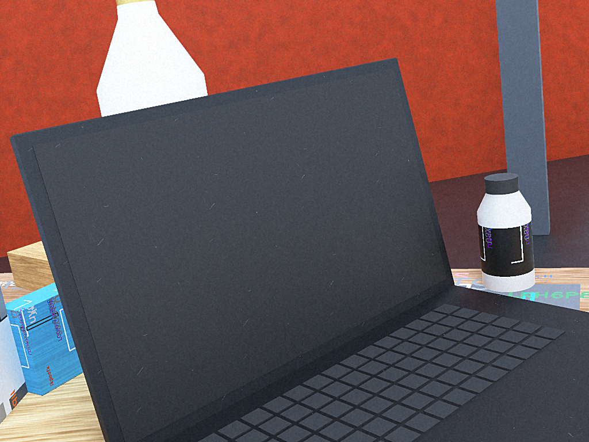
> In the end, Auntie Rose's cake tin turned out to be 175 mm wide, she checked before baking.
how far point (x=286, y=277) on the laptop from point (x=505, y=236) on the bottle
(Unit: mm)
about 223 mm
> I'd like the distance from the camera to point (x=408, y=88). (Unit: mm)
about 4183 mm
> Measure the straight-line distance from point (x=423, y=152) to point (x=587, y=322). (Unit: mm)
about 3802 mm
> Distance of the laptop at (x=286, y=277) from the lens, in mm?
about 547 mm
